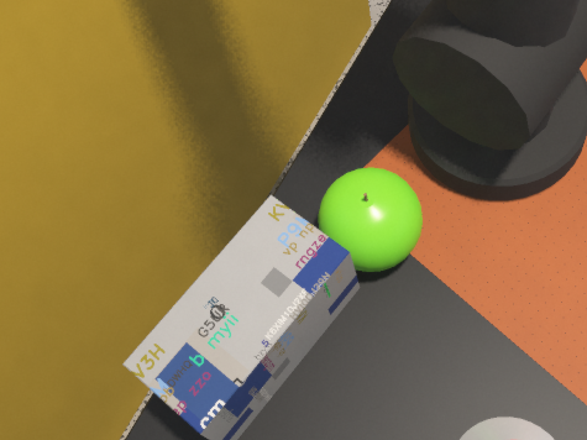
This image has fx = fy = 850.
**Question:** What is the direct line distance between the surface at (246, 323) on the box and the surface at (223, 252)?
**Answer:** 54 millimetres

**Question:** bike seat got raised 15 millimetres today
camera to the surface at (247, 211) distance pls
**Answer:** 1342 millimetres

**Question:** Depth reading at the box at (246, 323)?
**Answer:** 577 millimetres

